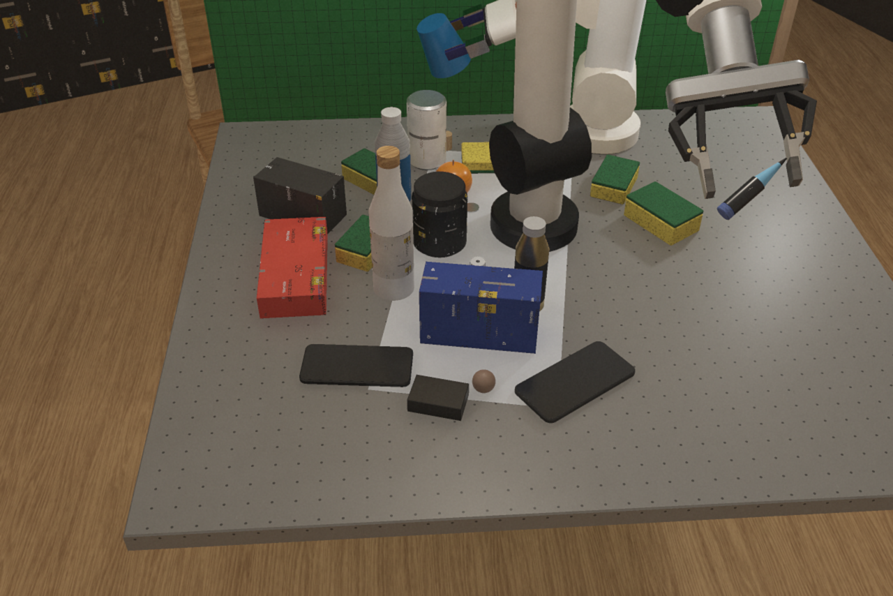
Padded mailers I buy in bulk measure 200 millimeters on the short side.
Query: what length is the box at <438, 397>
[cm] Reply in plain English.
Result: Around 7.2 cm long.
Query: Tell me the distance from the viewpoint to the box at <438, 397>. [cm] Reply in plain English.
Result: It's roughly 116.2 cm from the lens.
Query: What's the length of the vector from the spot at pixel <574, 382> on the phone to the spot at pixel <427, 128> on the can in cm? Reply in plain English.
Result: Roughly 55.1 cm.
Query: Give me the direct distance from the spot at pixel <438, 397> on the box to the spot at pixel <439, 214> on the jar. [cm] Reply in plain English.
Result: ~31.1 cm
